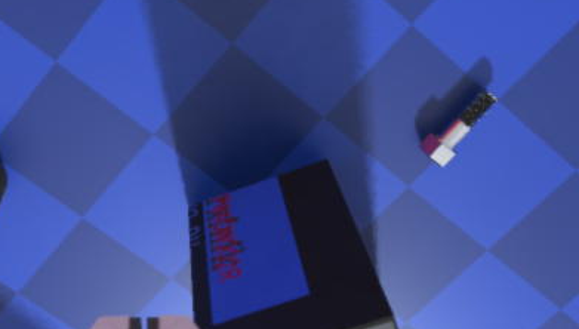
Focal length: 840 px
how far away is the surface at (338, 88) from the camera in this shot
25.4 cm
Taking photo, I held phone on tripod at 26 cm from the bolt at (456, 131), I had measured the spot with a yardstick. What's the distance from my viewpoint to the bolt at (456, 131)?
26 cm
